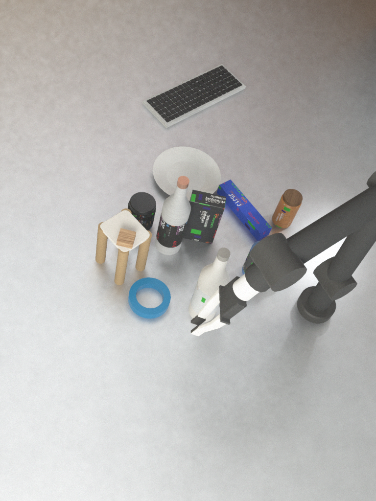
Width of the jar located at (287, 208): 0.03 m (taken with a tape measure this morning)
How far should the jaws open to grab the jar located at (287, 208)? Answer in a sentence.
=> In reality, the jar located at (287, 208) is 0.03 m wide.
